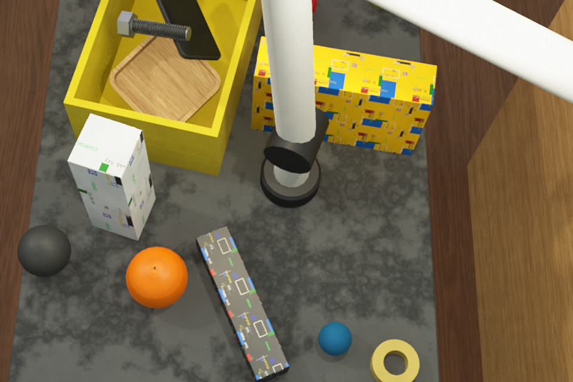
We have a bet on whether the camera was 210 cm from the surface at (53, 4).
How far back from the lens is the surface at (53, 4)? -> About 210.3 cm.
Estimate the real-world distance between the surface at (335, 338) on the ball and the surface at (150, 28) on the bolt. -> About 47.4 cm.
